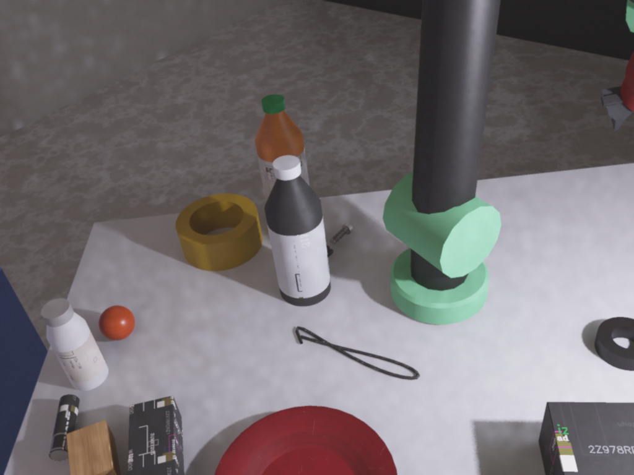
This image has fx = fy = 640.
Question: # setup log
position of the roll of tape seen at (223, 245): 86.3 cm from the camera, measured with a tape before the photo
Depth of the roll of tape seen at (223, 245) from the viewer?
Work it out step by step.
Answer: Depth = 86.3 cm (from the question)
Answer: 86.3 cm
